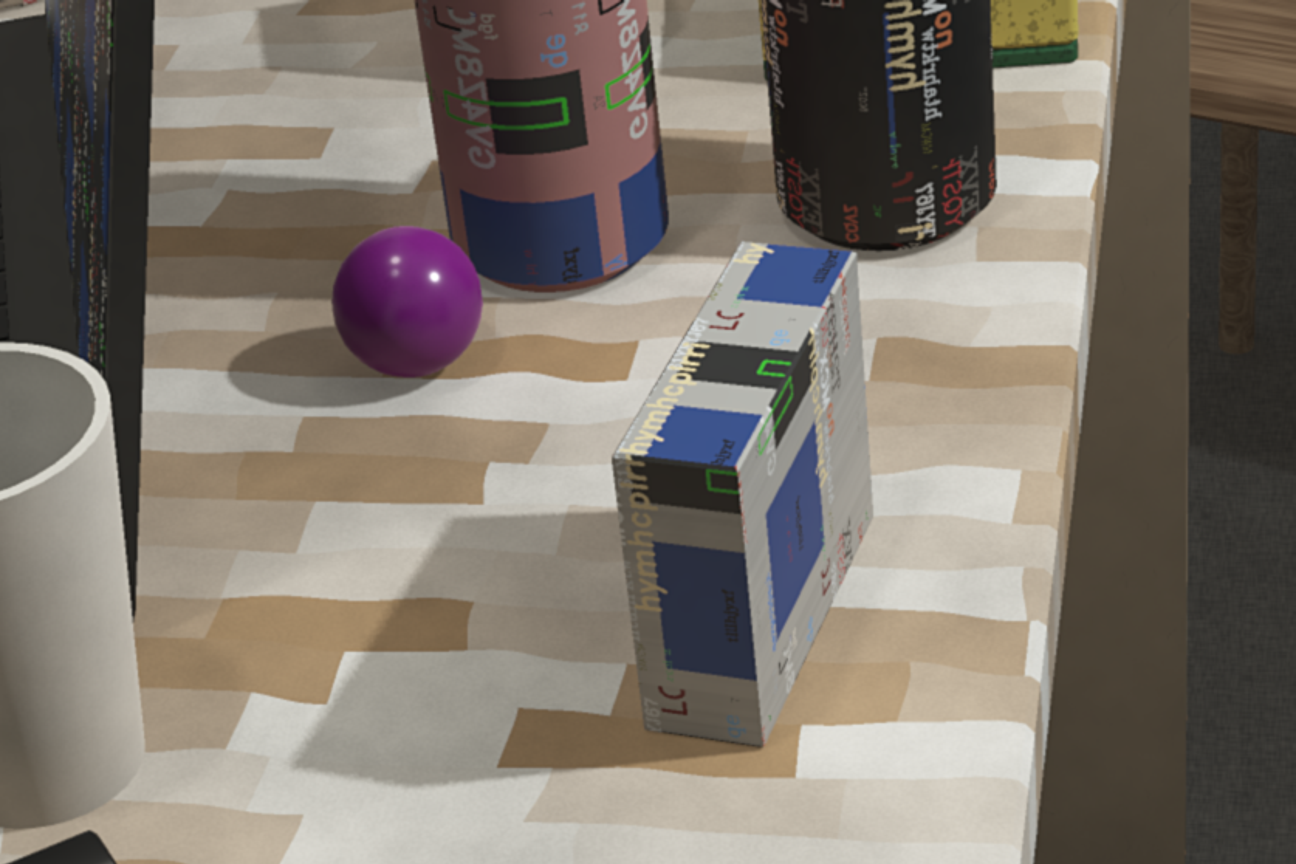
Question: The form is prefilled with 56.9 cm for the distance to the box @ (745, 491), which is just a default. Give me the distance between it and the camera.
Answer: 65 cm.

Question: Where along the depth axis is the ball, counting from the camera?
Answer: 80.1 cm.

